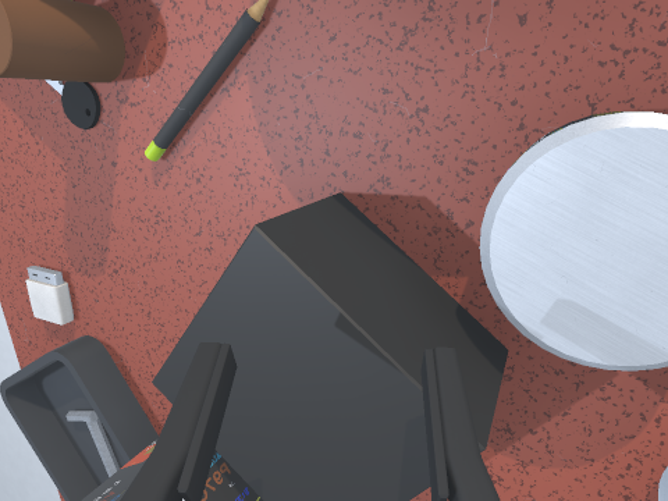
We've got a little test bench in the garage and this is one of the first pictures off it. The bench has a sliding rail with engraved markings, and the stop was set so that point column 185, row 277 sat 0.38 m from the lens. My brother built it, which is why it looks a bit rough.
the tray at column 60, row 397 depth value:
0.51 m
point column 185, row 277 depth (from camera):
0.38 m
